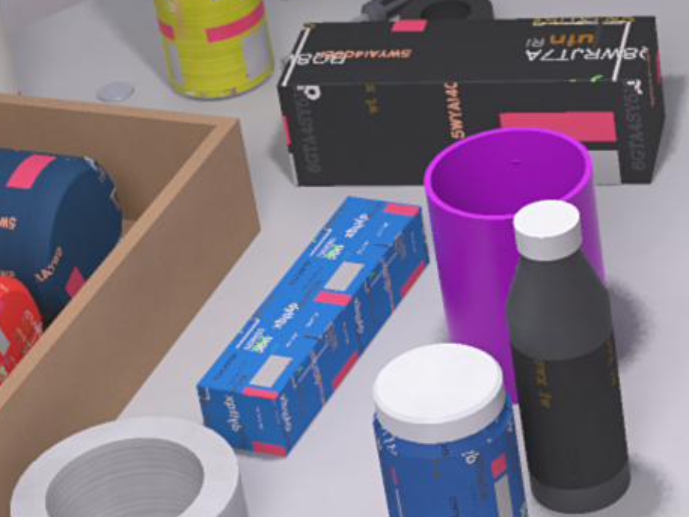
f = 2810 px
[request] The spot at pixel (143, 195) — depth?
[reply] ~160 cm
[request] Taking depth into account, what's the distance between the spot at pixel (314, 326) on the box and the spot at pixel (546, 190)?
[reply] ~14 cm
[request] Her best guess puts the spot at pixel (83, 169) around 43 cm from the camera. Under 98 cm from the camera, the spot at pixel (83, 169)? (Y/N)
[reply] N
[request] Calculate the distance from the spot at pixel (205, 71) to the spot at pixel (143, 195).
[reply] ~13 cm
